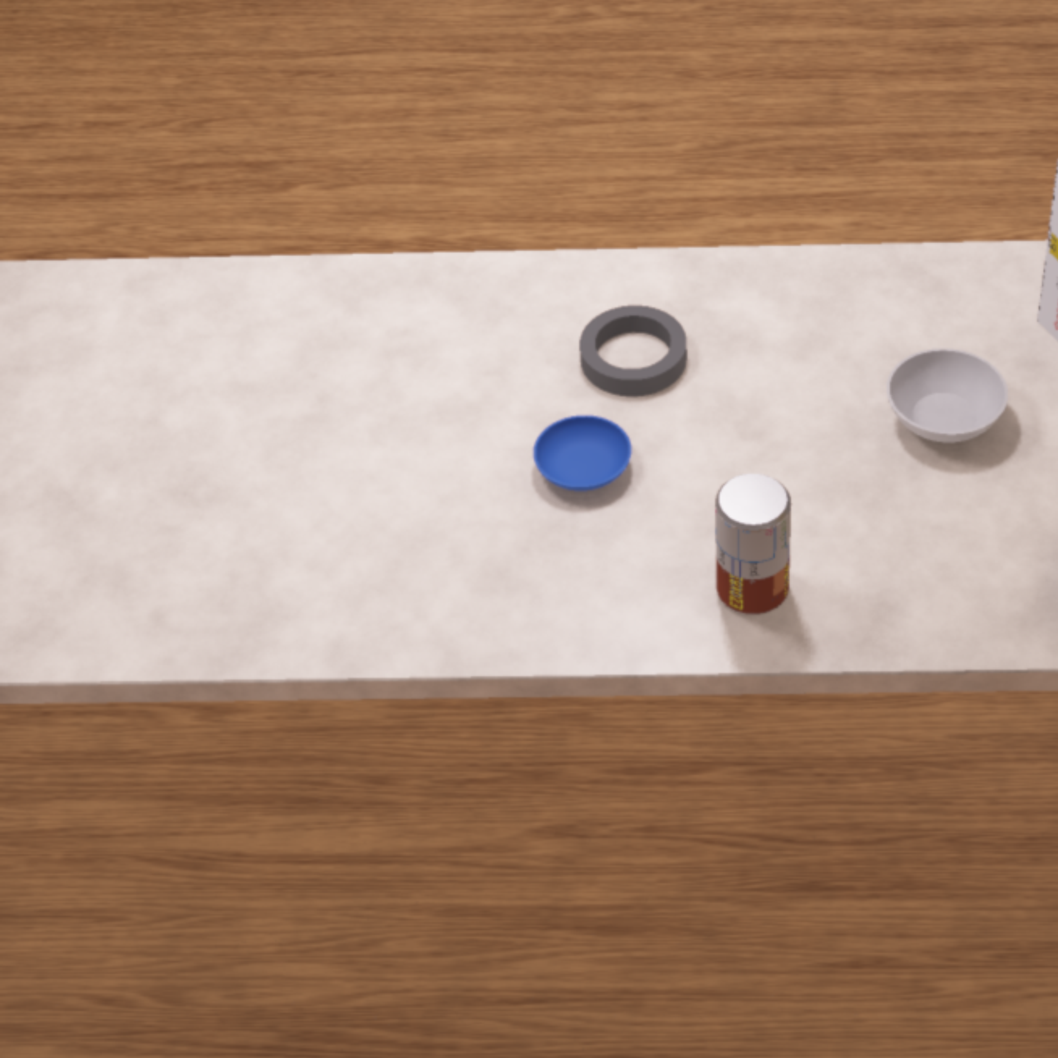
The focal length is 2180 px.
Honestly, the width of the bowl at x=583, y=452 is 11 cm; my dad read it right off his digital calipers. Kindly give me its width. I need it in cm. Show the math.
Real span = 11.0 cm (given)
There's nothing to calculate: the width is 11.0 cm.
